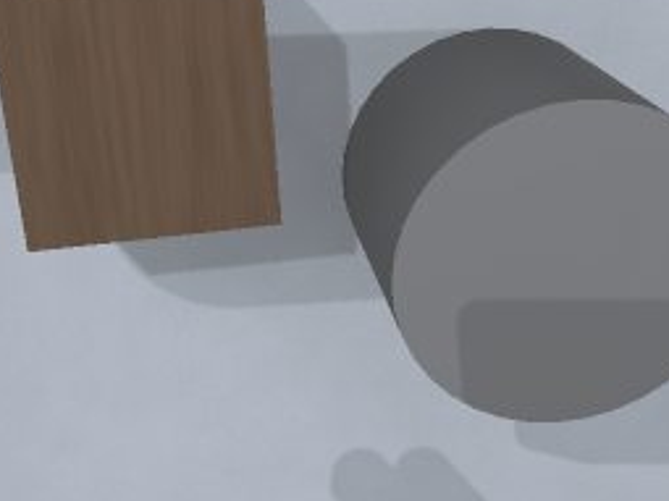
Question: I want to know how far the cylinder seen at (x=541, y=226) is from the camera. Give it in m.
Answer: 0.169m

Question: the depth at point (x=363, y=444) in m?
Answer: 0.235m

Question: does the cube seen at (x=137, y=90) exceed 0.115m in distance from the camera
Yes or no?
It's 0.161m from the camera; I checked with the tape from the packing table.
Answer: Yes

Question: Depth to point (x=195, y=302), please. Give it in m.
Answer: 0.218m

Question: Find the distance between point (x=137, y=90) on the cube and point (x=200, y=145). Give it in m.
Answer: 0.012m

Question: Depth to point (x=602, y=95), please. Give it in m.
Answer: 0.165m

